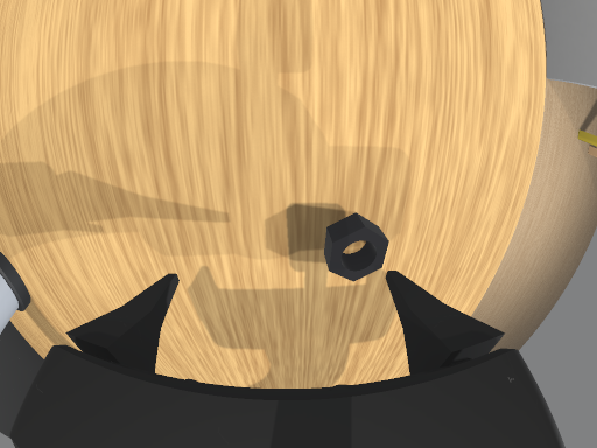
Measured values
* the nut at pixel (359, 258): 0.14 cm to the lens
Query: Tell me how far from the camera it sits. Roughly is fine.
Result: I think there's been a mix-up: it looks like 0.14 m, not 0.14 cm.
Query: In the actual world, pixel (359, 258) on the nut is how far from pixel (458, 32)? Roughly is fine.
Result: about 0.15 m
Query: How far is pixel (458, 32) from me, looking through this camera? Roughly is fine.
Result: about 0.08 m
